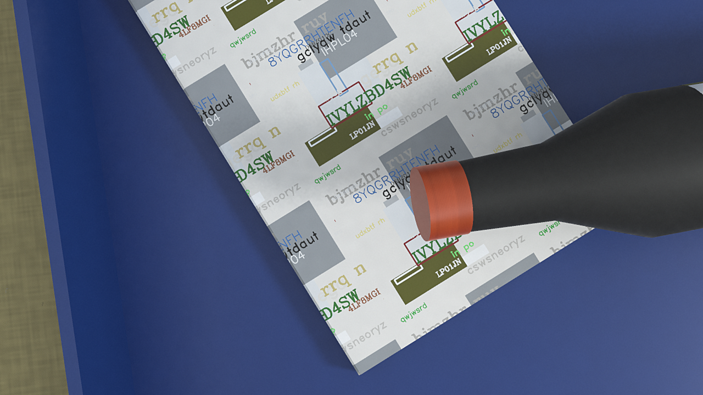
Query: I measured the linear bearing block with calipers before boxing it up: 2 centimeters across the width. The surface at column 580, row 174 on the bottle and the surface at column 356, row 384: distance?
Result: 14.5 centimeters
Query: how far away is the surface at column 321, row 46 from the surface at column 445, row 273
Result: 11.8 centimeters
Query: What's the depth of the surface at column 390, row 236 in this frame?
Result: 39.5 centimeters
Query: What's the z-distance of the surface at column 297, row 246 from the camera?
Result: 39.5 centimeters
